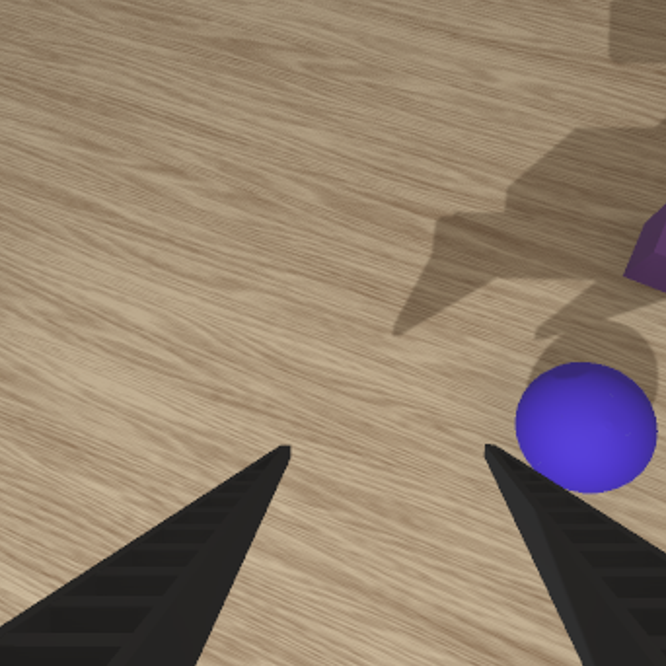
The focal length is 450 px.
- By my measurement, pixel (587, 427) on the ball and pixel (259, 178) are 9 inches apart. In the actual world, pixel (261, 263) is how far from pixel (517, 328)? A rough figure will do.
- 6 inches
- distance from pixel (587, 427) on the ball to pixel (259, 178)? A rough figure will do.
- 9 inches
